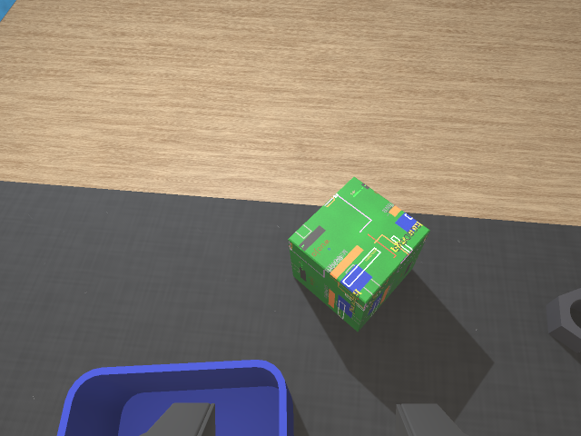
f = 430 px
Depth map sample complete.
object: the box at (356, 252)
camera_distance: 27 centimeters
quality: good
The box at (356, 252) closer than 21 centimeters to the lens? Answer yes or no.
No.

